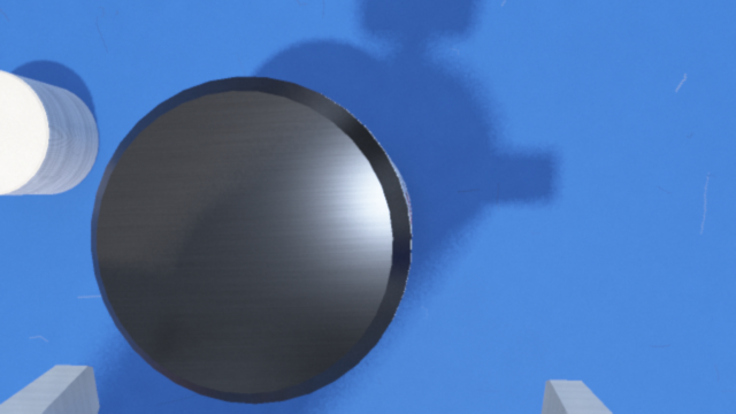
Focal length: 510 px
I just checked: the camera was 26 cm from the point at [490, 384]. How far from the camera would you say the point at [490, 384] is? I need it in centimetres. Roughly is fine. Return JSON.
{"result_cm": 26}
